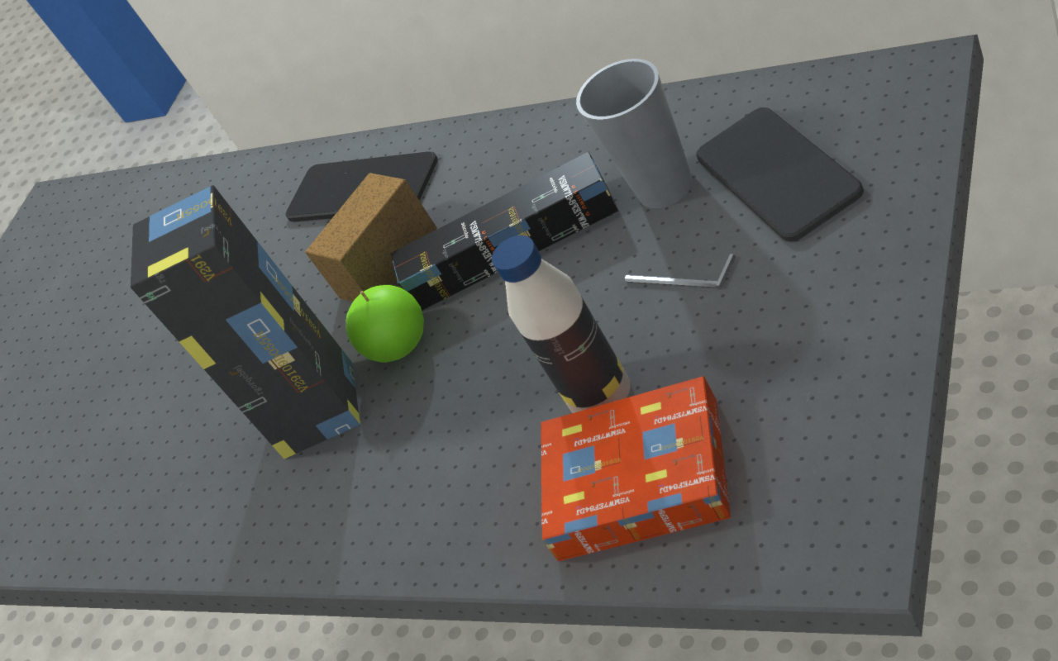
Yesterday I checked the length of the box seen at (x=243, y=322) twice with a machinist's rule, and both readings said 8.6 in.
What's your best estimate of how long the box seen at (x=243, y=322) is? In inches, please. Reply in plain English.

8.6 in end to end.

